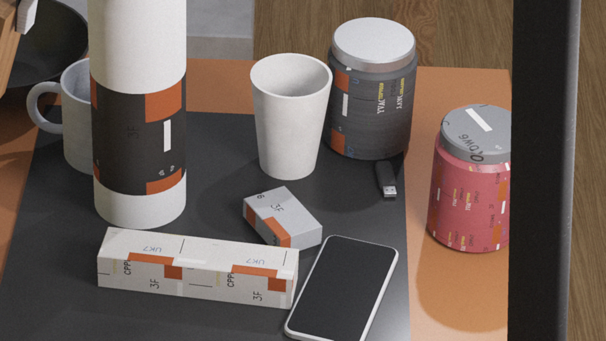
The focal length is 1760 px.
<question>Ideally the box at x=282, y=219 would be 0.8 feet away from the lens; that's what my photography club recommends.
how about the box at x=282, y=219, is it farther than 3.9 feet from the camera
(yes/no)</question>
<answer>Yes.</answer>
